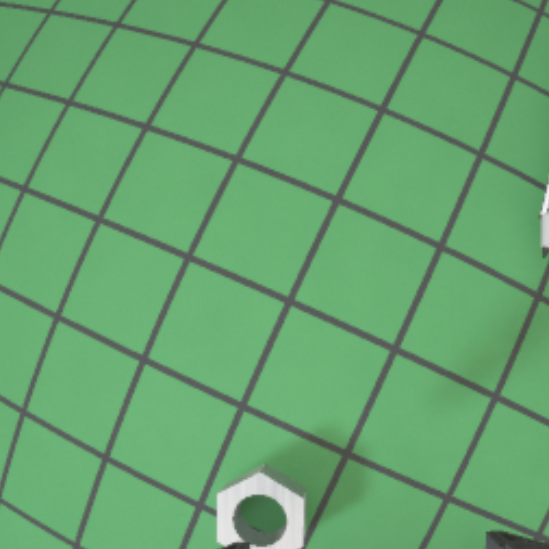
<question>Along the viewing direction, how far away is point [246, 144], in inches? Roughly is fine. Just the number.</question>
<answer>9</answer>
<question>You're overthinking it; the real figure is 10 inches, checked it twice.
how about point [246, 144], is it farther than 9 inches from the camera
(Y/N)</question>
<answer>Y</answer>
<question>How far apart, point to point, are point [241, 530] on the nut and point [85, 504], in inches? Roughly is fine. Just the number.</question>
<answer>3</answer>
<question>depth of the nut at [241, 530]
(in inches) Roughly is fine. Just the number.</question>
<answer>8</answer>
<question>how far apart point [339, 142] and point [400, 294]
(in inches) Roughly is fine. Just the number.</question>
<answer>3</answer>
